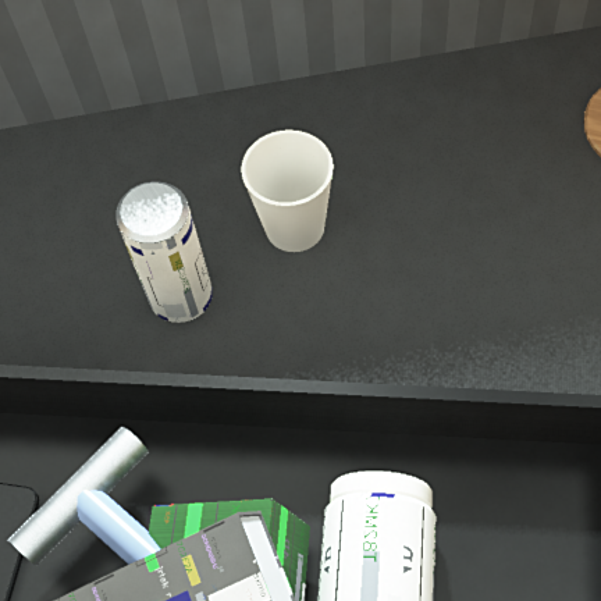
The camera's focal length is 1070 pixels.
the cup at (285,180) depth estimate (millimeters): 910
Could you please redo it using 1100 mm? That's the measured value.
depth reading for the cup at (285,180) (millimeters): 1100
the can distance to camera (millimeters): 949
